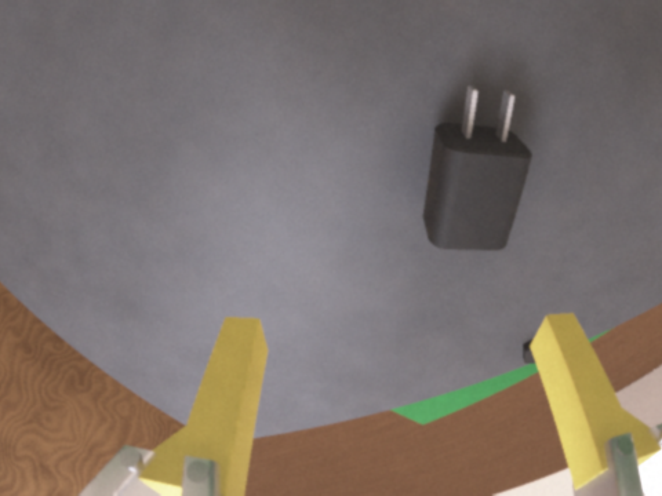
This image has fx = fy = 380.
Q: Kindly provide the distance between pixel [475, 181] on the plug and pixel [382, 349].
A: about 12.7 centimetres
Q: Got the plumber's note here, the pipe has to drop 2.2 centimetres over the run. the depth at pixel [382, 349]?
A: about 20.9 centimetres
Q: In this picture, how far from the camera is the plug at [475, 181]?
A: about 11.2 centimetres
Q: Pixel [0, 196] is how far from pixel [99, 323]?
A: about 10.6 centimetres
